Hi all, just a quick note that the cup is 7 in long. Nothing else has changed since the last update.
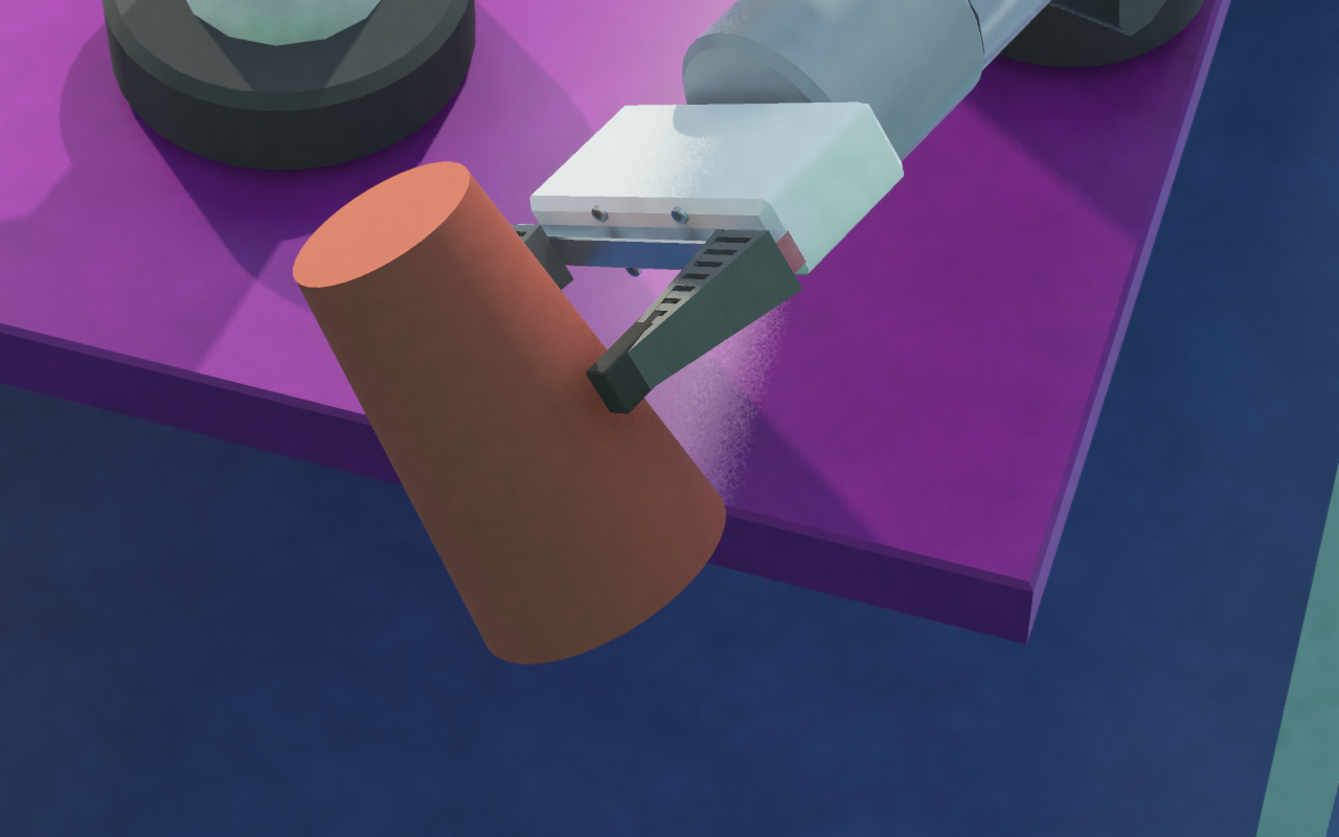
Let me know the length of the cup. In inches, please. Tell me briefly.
7 in end to end.

